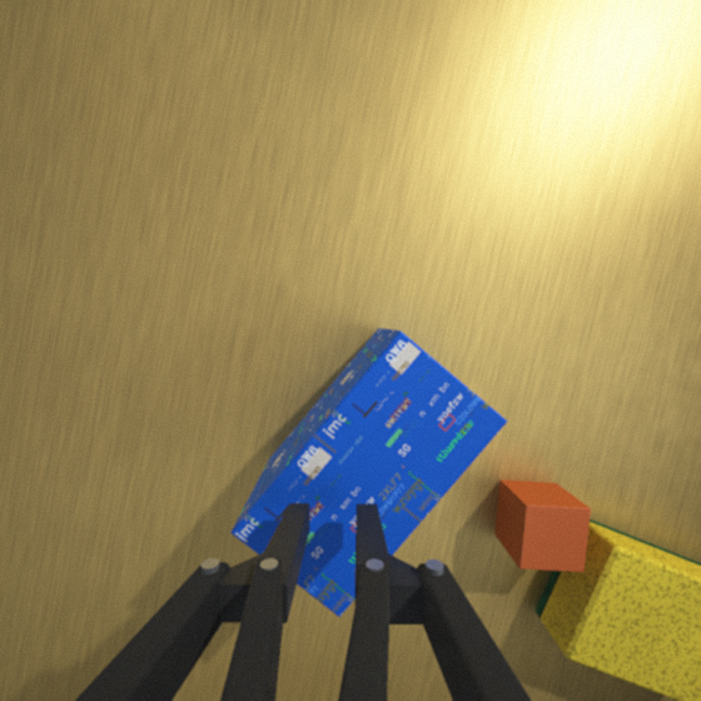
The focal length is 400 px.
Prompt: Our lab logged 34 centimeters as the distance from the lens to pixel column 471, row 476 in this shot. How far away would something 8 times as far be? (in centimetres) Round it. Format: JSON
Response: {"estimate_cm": 272}

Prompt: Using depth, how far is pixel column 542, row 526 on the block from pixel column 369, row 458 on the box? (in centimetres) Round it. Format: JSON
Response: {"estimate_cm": 17}

